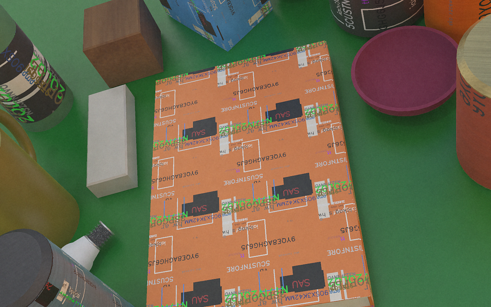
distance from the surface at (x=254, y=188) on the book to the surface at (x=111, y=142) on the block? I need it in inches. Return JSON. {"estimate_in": 5.6}
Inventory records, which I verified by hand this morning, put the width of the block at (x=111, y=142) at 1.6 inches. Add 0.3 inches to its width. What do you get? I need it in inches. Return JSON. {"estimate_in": 1.9}
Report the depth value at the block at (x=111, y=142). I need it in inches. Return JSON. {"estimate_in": 20.2}
